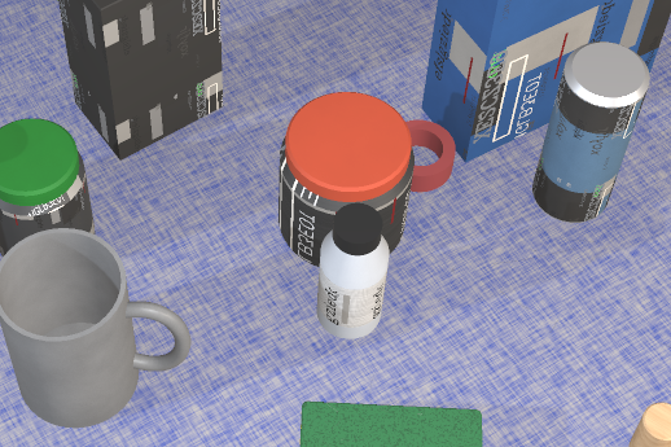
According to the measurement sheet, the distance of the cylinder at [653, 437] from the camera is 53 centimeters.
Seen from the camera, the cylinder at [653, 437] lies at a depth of 53 centimeters.
